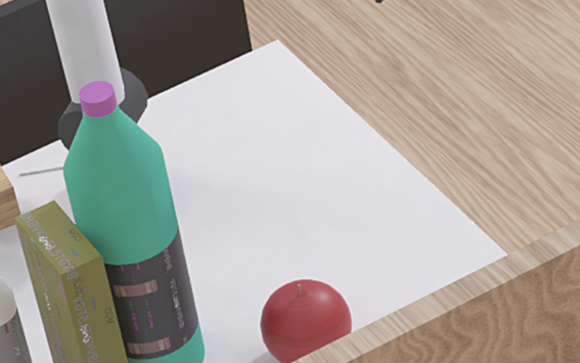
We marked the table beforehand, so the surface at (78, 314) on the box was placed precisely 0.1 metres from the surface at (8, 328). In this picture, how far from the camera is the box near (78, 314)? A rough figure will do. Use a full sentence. The box near (78, 314) is at a depth of 1.8 metres.
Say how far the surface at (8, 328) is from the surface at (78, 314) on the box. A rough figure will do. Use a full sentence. The vector from the surface at (78, 314) on the box to the surface at (8, 328) has a length of 0.1 metres.
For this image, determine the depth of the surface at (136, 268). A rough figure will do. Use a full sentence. The range from the camera to the surface at (136, 268) is 1.8 metres.
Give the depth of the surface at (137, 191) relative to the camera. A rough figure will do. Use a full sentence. The distance between the lens and the surface at (137, 191) is 1.8 metres.
